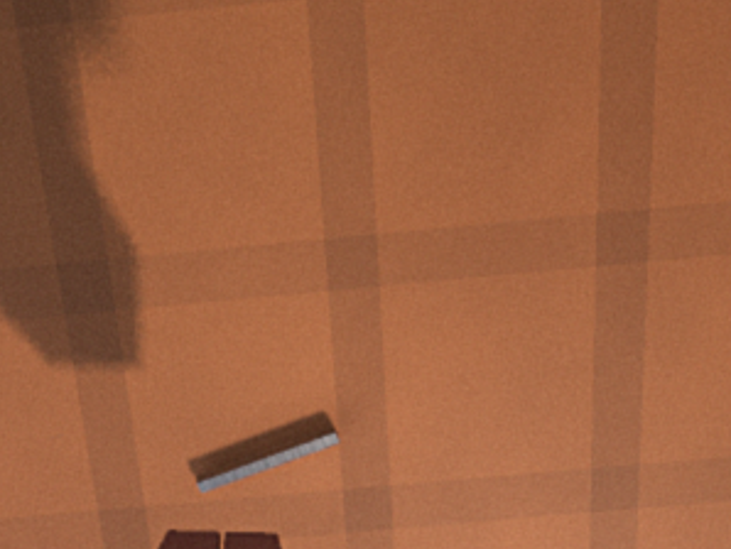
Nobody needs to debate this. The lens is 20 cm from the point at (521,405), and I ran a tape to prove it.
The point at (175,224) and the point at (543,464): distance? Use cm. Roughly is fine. 11 cm
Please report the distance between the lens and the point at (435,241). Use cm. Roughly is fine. 19 cm
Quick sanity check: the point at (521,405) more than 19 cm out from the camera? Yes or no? yes
